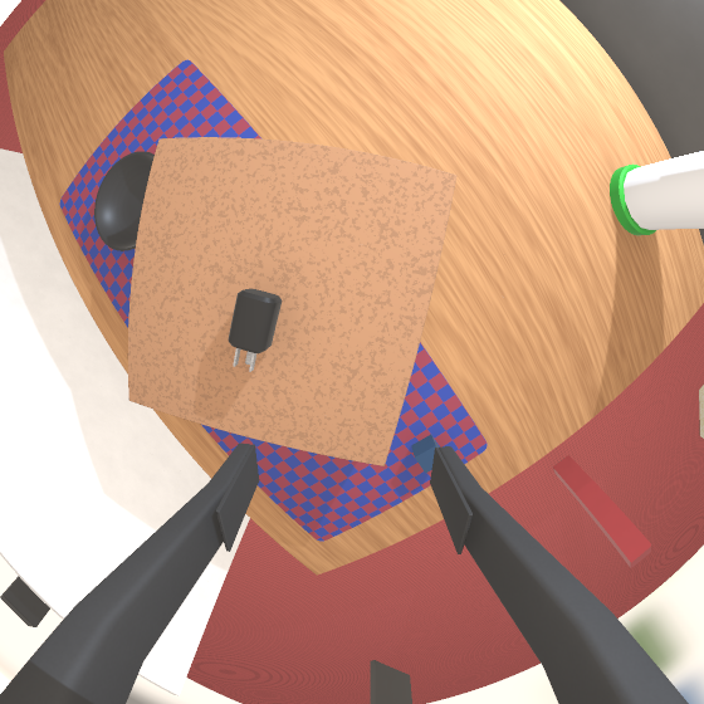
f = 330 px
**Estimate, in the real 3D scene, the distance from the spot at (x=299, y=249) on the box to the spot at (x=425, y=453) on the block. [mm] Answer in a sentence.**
It's about 235 millimeters.

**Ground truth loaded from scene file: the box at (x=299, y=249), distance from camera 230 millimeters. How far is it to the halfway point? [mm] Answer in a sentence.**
Going by the figure you gave, it's 115 millimeters.

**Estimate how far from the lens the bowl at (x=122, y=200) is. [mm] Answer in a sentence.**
That's 292 millimeters.

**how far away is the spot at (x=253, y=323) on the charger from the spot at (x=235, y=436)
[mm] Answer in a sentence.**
I get 208 millimeters.

